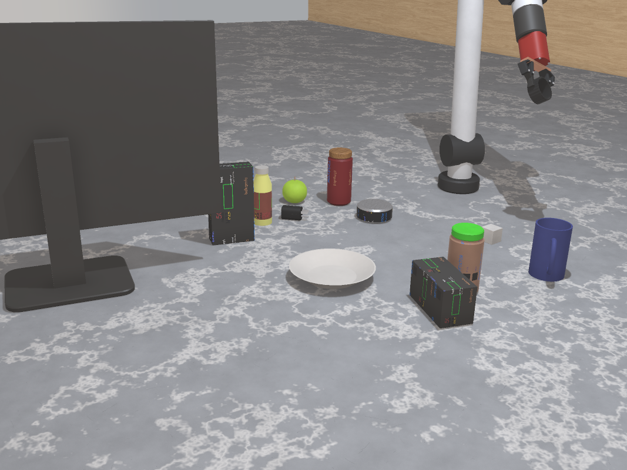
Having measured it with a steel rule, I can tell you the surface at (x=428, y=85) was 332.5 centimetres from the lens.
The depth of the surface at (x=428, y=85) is 332.5 centimetres.
